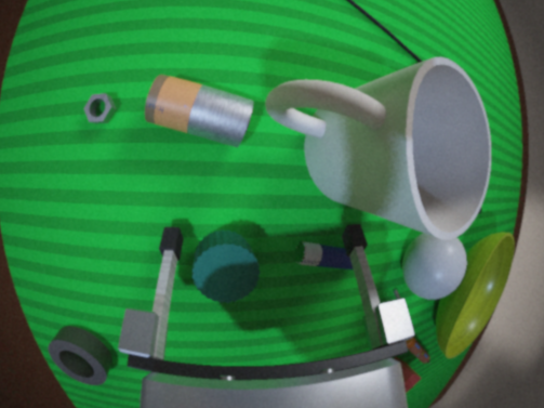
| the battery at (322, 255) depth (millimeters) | 142 |
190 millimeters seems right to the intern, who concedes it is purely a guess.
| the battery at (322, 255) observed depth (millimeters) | 142 |
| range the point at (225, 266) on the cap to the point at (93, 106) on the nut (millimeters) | 118 |
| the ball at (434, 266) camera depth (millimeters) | 138 |
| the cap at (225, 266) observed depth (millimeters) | 117 |
